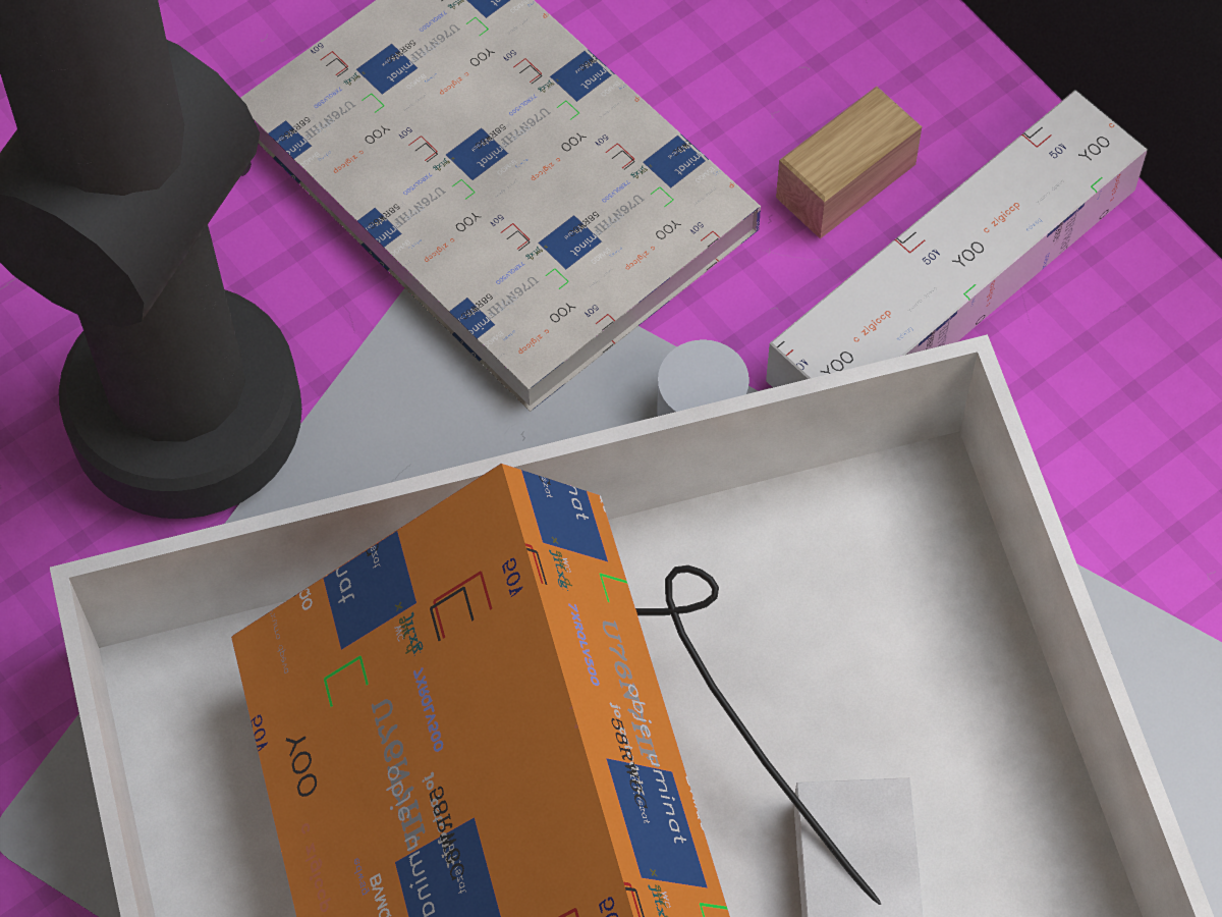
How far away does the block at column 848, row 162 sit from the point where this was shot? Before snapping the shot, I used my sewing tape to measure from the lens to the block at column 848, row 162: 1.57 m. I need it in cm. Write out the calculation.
Distance from the camera = 157.0 cm (from the question)
So the depth is 157.0 cm.
